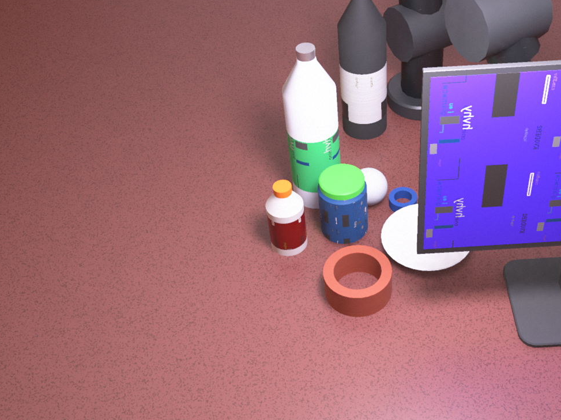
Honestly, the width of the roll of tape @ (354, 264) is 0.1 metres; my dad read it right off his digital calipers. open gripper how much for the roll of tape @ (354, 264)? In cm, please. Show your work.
True size = 10.0 cm, as given
There's nothing to calculate: the width is 10.0 cm.
